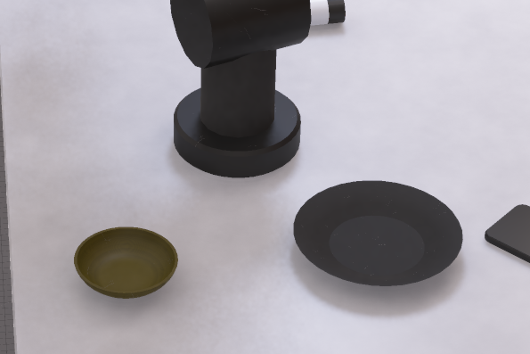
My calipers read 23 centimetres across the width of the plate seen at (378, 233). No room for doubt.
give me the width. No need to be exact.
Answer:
23 centimetres
